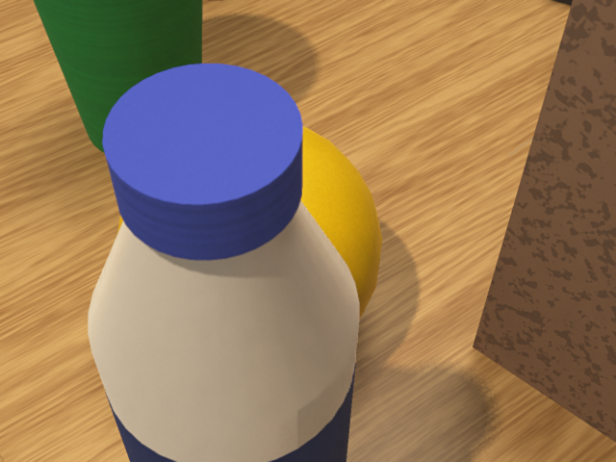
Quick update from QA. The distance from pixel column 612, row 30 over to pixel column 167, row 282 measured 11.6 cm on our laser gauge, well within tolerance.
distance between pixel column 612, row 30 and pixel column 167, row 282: 11.6 cm.
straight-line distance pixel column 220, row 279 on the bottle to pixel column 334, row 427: 5.8 cm.
